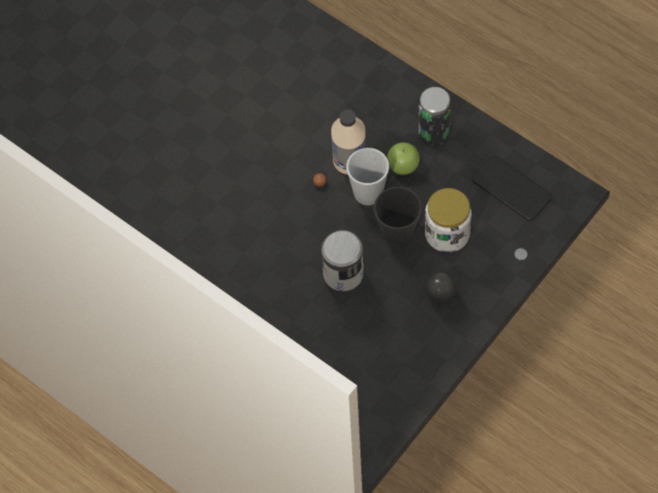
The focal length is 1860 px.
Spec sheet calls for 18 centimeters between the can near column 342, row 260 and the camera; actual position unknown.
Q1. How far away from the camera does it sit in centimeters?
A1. 336

